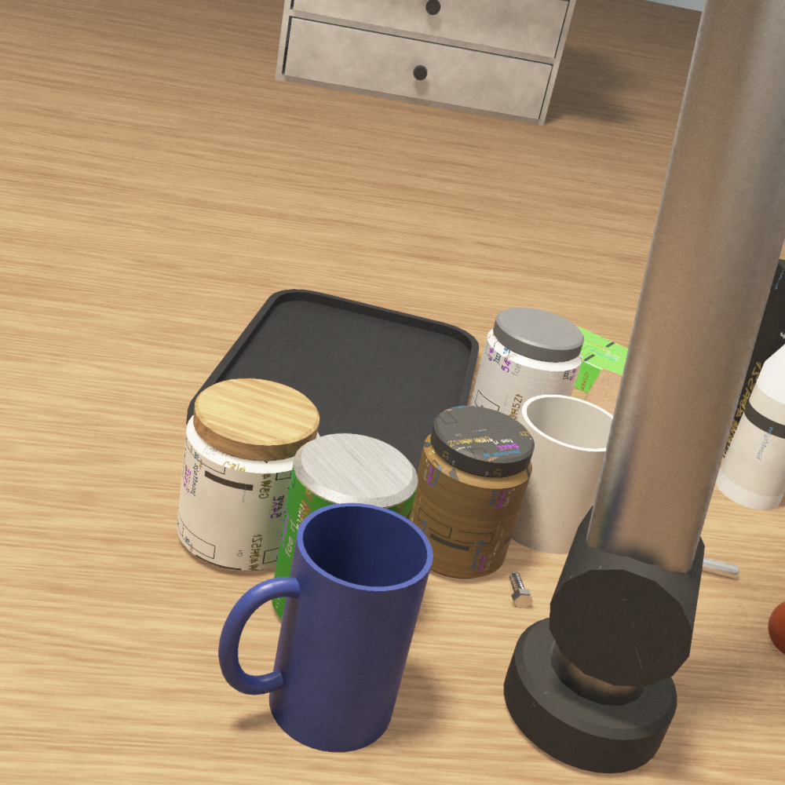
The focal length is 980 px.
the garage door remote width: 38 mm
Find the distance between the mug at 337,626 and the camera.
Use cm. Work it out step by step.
True span ≈ 9.3 cm
Opposite edges: (238, 599), (410, 644)
Span in the image = √((410 − 238)² + (644 − 599)²) = 178 px
Depth = focal length × true span ÷ span in the image = 980 × 9.3 ÷ 178 = 51.2 cm
